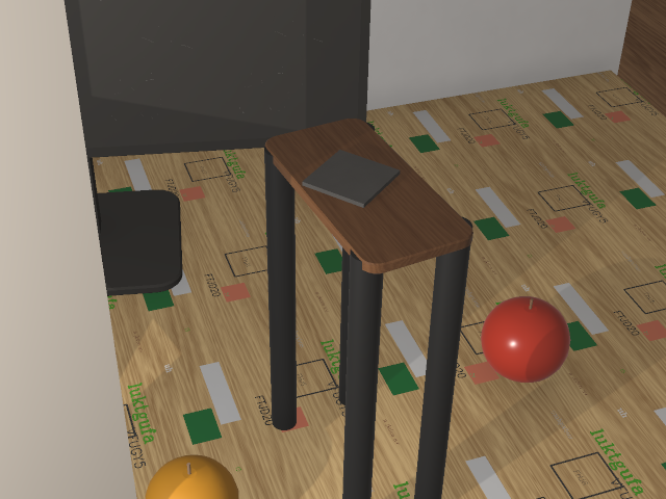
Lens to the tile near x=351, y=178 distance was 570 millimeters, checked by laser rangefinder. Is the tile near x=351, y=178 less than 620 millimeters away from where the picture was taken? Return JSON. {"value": true}
